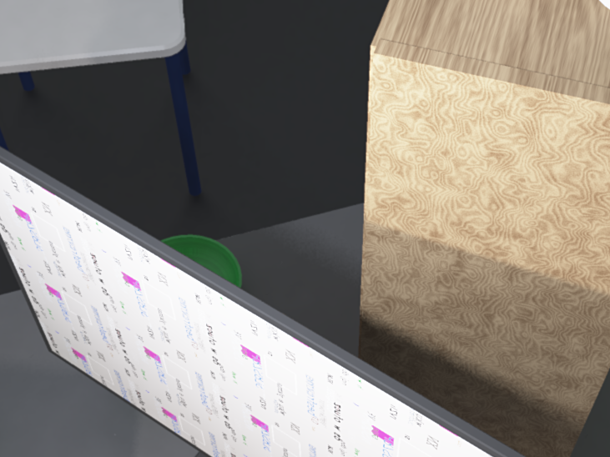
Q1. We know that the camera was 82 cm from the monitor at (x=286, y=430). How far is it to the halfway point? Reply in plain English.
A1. It works out to 41 cm.

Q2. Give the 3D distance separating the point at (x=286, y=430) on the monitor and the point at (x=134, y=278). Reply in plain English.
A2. I get 16.9 cm.

